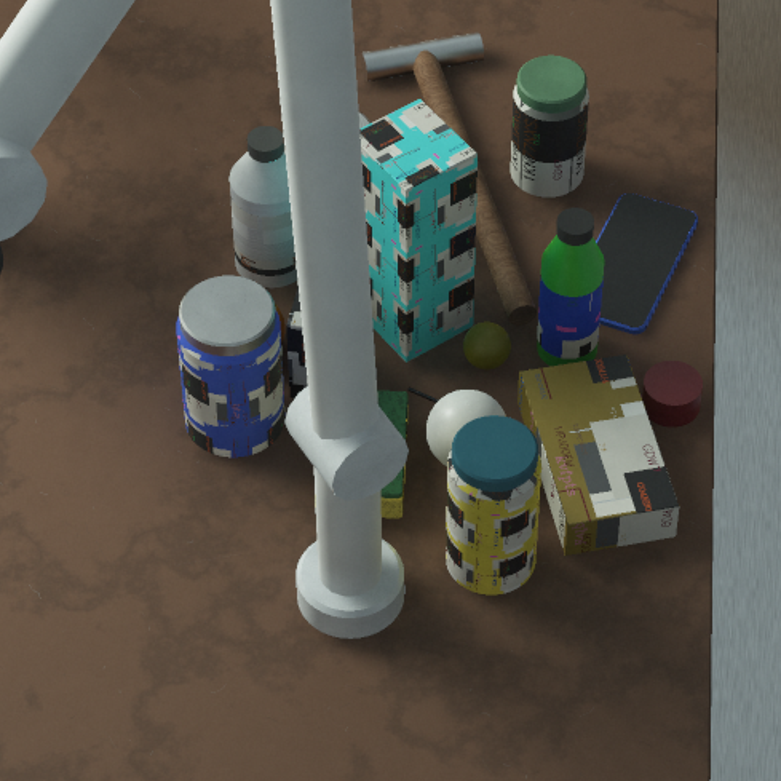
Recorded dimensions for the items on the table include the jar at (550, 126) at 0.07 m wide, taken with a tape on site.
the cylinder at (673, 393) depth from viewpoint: 2.6 m
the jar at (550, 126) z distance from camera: 2.71 m
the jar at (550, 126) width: 0.07 m
